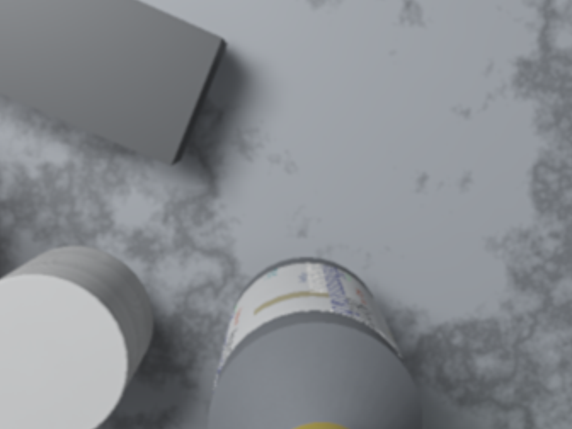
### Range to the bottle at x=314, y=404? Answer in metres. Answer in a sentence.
In camera coordinates, the bottle at x=314, y=404 has a depth of 0.223 meters.

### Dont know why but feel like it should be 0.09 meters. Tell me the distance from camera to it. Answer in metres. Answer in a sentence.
The distance between the lens and the bottle at x=314, y=404 is 0.223 meters.

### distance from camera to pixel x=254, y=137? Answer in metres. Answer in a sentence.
The depth of pixel x=254, y=137 is 0.347 meters.

